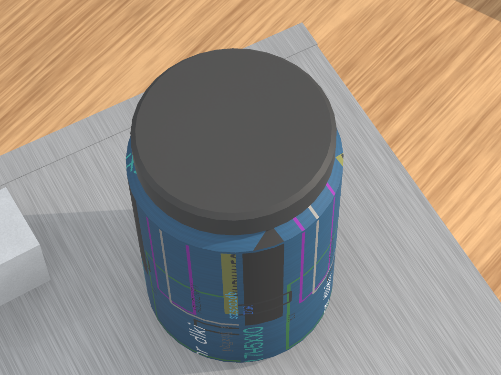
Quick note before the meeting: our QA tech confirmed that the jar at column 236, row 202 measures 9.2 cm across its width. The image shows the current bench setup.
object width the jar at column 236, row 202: 9.2 cm
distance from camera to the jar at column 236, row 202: 54.3 cm
